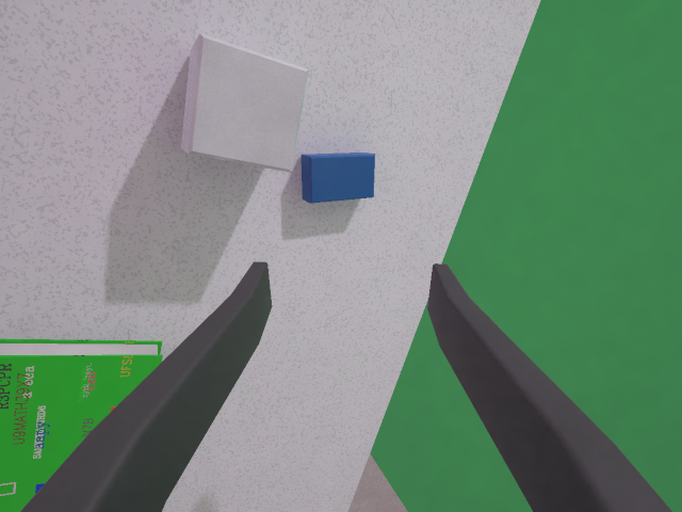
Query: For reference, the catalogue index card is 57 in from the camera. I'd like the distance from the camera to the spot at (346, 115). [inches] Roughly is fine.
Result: 7 in
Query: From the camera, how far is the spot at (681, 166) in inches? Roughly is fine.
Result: 17 in
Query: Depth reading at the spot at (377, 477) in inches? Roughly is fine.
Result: 67 in
